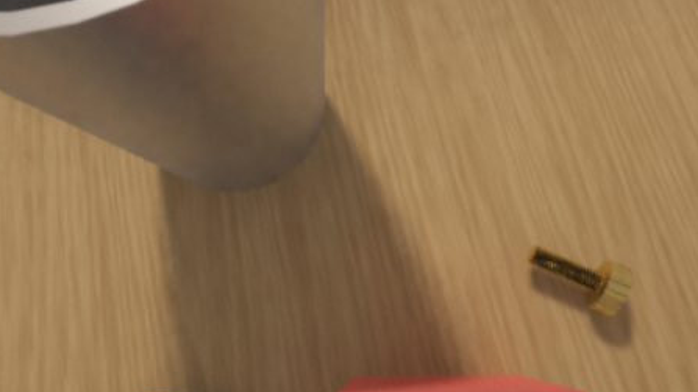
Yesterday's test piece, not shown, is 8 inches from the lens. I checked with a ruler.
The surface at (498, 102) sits 6 inches from the camera.
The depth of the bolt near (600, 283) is 5 inches.
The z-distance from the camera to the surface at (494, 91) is 6 inches.
